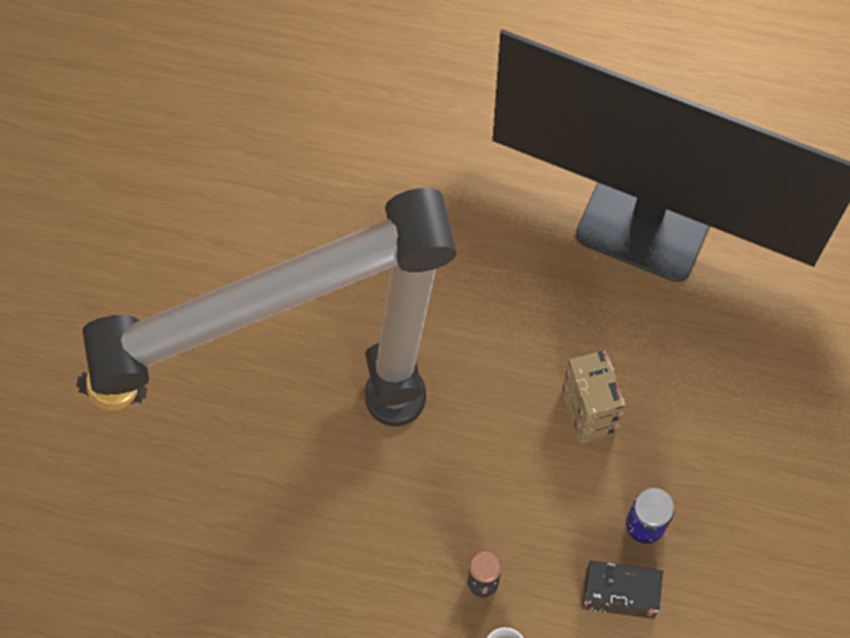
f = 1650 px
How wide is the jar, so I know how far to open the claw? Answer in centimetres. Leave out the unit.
6

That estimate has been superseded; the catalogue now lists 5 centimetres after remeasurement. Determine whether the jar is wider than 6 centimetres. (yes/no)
no

